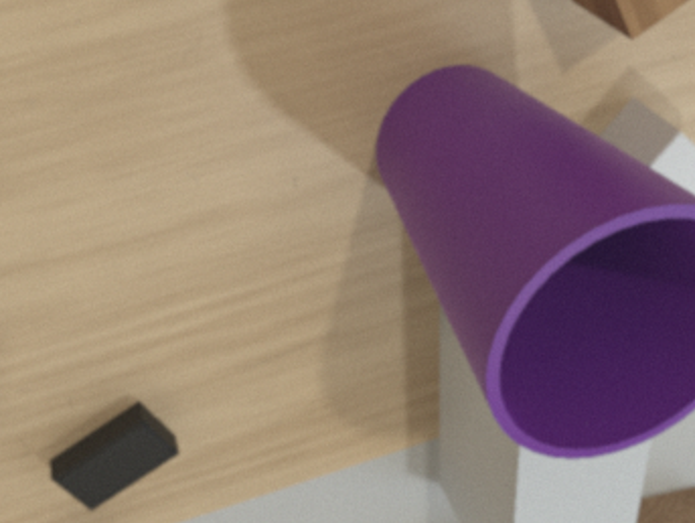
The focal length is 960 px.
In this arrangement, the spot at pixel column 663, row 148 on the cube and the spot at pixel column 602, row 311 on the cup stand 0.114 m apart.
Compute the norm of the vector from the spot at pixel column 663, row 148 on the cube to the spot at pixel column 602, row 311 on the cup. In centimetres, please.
11.4 cm
